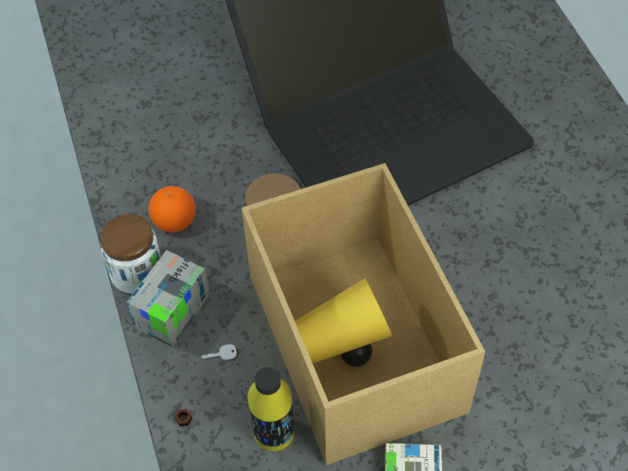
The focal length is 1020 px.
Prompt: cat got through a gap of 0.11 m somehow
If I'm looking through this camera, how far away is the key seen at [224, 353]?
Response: around 1.37 m

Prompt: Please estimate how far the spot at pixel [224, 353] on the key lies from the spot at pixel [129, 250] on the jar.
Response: around 0.19 m

